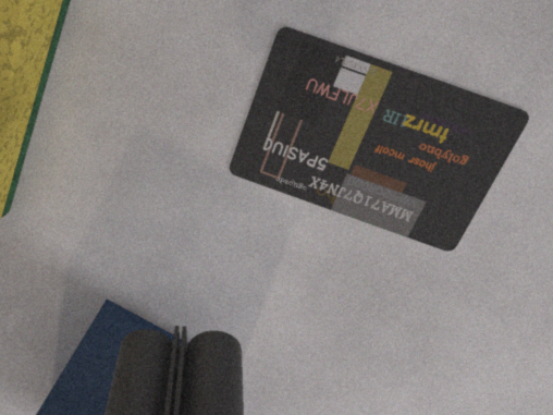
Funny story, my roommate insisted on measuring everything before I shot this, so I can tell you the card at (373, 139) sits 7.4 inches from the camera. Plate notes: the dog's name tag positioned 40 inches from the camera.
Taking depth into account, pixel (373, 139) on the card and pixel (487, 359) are 3.9 inches apart.
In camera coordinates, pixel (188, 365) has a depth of 4.9 inches.
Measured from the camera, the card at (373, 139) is 7.4 inches away.
